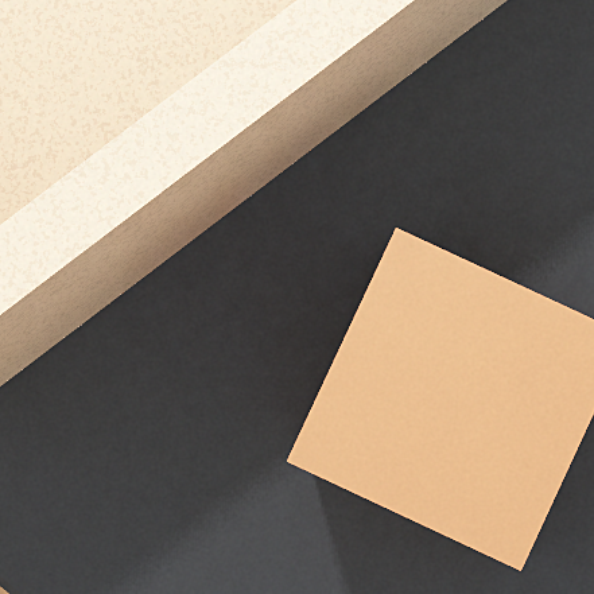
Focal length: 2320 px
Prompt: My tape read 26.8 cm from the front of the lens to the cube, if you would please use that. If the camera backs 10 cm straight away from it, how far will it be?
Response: 36.8 cm

